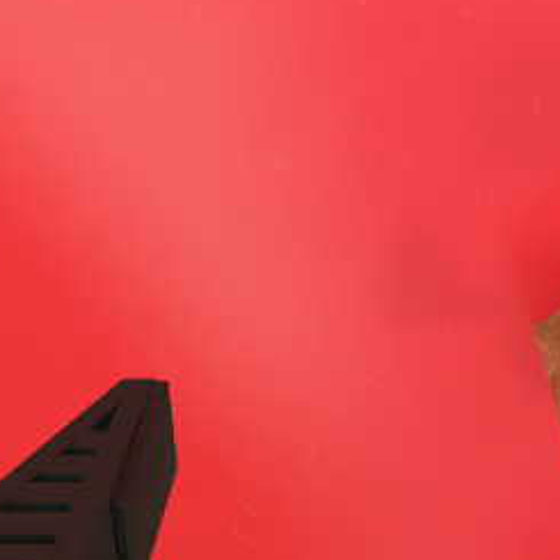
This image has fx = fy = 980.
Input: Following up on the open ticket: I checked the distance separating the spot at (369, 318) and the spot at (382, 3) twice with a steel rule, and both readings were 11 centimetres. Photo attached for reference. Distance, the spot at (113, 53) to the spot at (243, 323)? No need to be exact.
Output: ~10 centimetres
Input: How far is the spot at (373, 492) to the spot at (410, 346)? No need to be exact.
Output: ~8 centimetres
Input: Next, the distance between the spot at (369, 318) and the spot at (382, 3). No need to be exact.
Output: 11 centimetres
